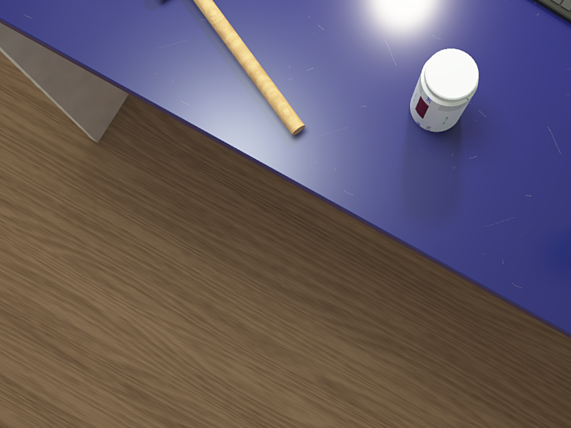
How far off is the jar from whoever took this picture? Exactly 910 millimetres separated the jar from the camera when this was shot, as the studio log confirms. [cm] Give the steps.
Distance = 91.0 cm, as given
No estimate is needed, so the answer is 91.0 cm.
